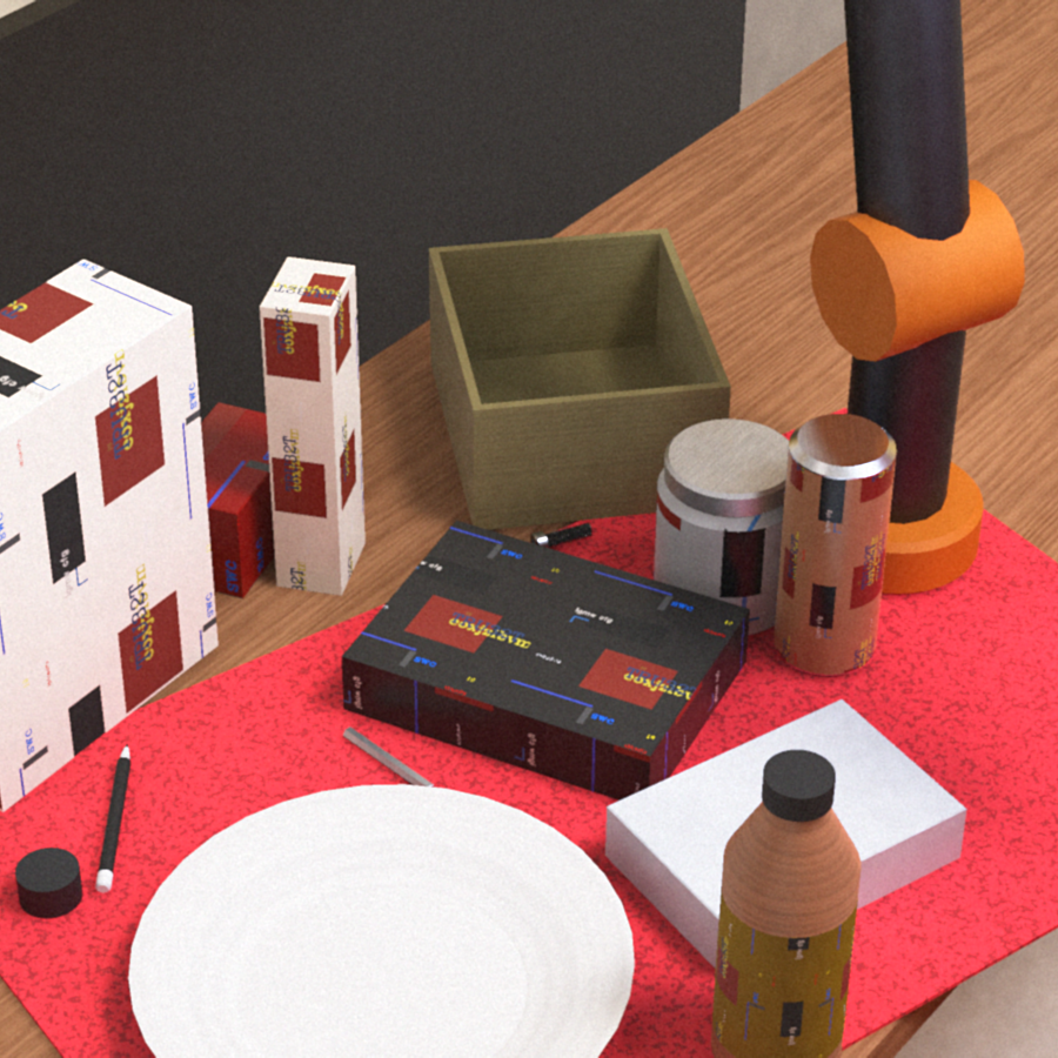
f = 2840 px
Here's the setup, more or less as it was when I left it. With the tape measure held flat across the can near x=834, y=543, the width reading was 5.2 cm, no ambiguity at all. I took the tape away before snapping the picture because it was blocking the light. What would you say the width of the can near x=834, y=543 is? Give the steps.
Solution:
True size = 5.2 cm, as given
There's nothing to calculate: the width is 5.2 cm.
